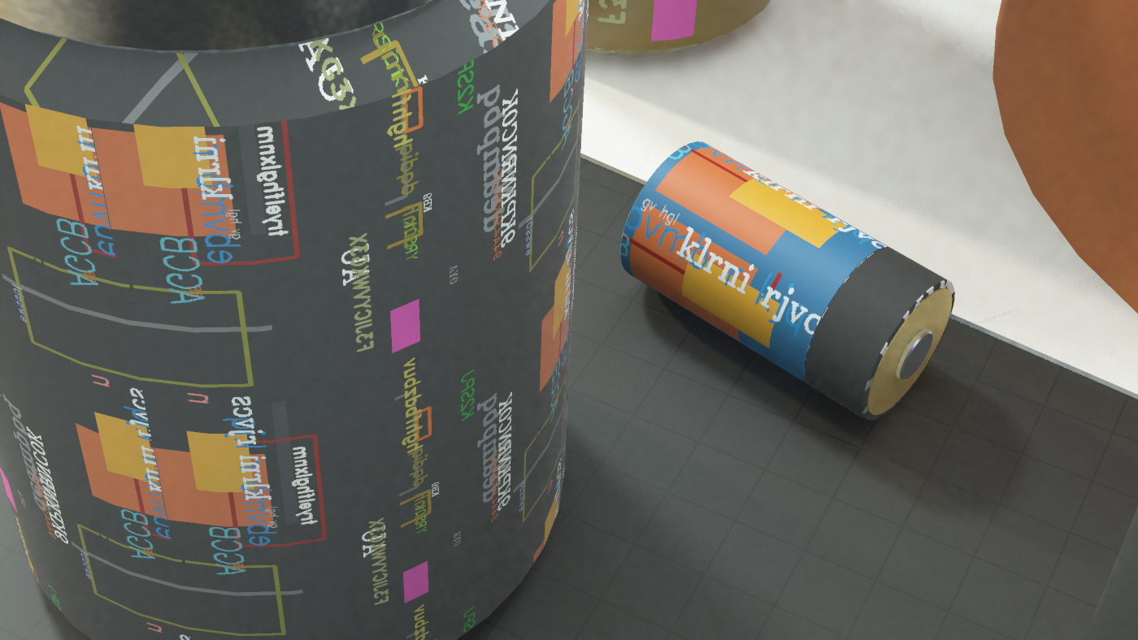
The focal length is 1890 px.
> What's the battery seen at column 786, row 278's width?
I'd estimate 2.5 cm.
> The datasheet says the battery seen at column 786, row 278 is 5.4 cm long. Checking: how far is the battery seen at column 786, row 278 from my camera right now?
The camera is 29.9 cm from the battery seen at column 786, row 278.
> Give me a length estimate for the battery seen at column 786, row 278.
5.4 cm end to end.
